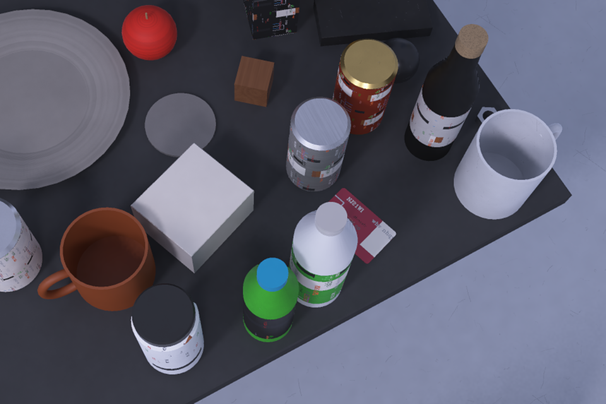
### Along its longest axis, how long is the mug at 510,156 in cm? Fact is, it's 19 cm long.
19

